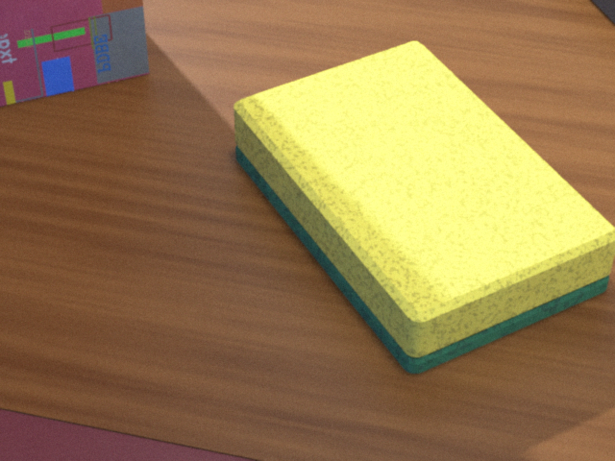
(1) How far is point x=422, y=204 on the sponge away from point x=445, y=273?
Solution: Around 29 mm.
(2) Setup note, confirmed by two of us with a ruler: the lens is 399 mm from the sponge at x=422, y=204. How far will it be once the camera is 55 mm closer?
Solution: It works out to 344 mm.
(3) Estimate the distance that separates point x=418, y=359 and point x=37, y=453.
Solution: 106 mm
